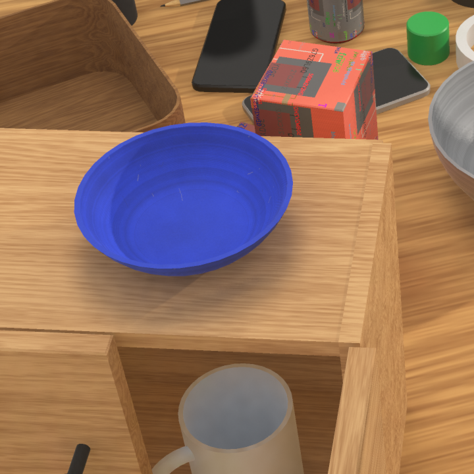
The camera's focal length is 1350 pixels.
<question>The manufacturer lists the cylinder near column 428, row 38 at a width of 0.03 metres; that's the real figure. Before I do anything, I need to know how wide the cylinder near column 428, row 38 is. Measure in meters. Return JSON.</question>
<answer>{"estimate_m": 0.03}</answer>
